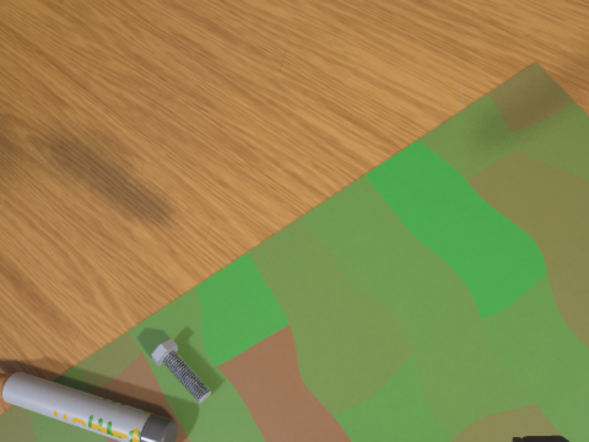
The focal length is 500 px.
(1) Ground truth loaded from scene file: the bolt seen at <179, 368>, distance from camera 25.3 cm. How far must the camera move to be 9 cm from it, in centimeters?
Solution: 16.3 cm
